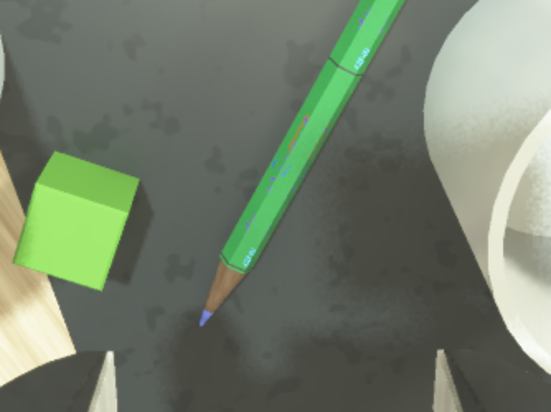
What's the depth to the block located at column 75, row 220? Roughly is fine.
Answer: 9 inches
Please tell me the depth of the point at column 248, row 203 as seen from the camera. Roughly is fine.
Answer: 10 inches
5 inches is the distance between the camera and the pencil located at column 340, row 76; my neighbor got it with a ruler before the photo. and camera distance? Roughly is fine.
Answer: 5 inches
